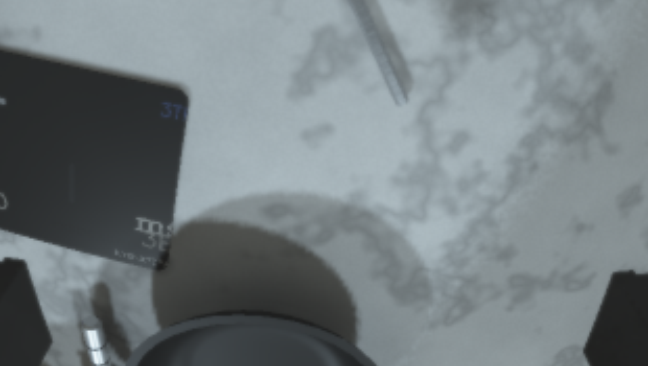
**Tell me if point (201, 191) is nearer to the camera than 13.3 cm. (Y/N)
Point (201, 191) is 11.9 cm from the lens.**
Y

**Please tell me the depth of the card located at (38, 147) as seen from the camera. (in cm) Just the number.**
11.2

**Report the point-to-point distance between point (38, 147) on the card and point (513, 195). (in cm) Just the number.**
10.7

